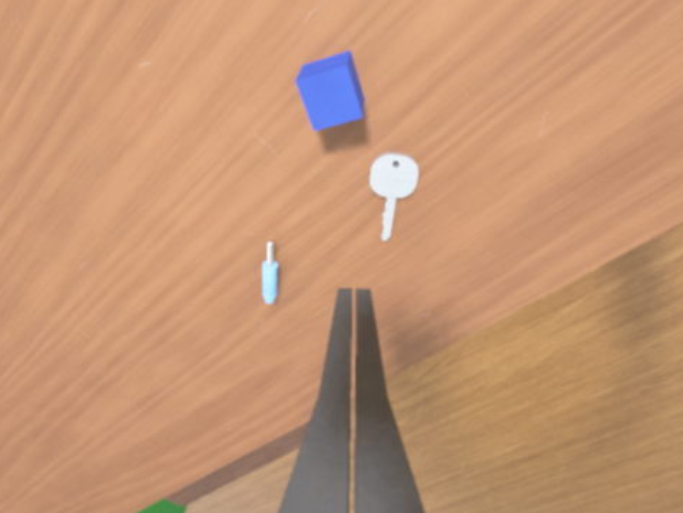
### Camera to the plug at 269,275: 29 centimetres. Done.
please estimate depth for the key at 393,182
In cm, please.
25

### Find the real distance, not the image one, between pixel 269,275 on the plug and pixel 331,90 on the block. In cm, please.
12.6

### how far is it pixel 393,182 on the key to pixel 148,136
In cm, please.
13.1

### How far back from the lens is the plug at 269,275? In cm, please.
29

